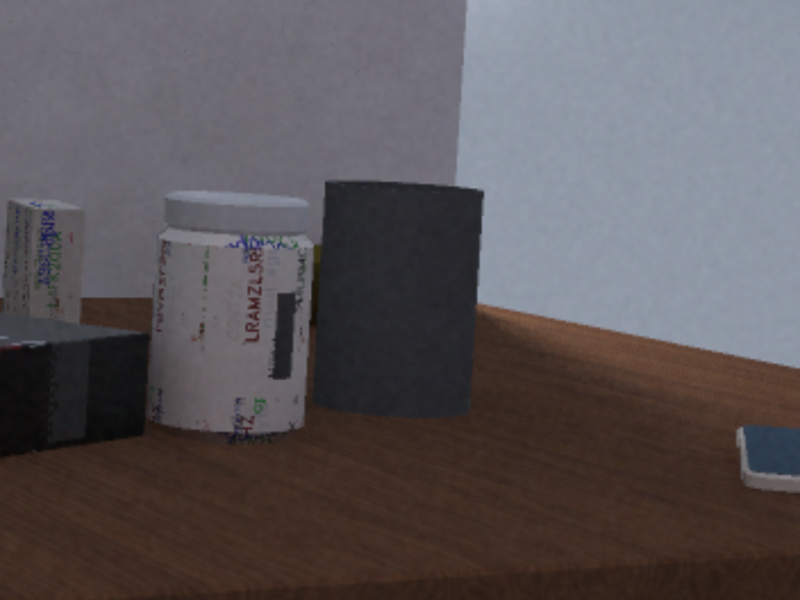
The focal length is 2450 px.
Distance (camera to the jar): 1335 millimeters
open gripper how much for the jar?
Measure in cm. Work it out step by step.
Depth ≈ 133.5 cm (as stated)
Edges: (152, 313), (308, 322)
Size in pixels = sqrt((308 - 152)^2 + (322 - 313)^2) = 156 px
True size = depth * size in pixels / focal length = 133.5 * 156 / 2450 = 8.5 cm
